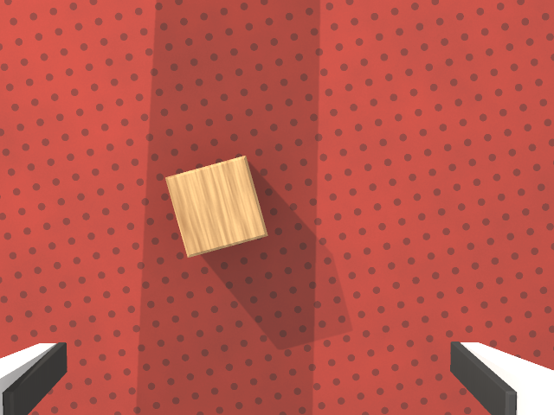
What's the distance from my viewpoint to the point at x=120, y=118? Roughly 34.2 cm.
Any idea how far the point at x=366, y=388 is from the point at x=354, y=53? Roughly 19.7 cm.
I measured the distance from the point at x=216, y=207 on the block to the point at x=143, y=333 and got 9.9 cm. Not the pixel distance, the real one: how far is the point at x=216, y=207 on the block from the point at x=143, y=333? 9.9 cm.
